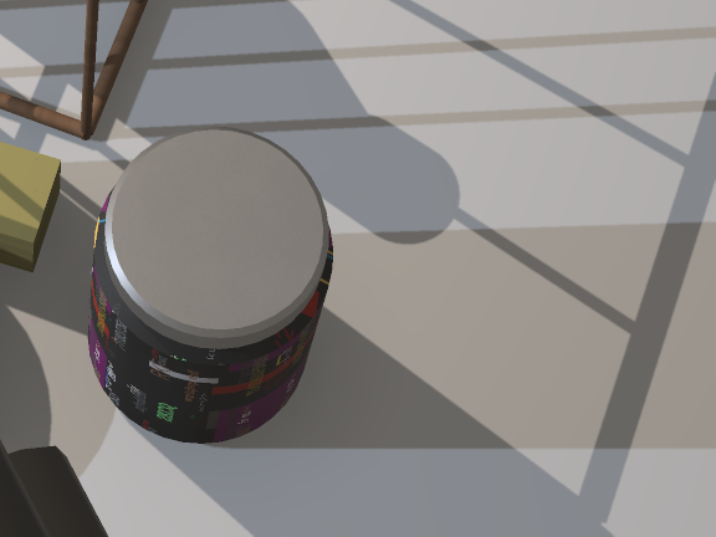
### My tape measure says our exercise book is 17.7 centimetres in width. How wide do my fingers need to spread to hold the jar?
7.2 centimetres.

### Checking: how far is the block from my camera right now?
101.1 centimetres.

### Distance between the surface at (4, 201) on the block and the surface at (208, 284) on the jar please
11.8 centimetres.

